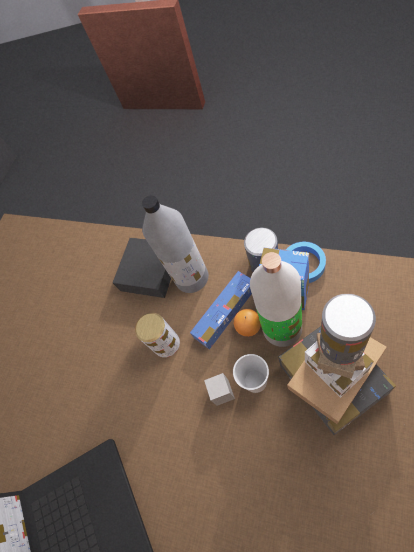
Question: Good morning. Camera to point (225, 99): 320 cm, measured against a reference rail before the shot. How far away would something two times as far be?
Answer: That comes to 640 cm.

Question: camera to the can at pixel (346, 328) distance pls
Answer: The camera is 61.9 cm from the can at pixel (346, 328).

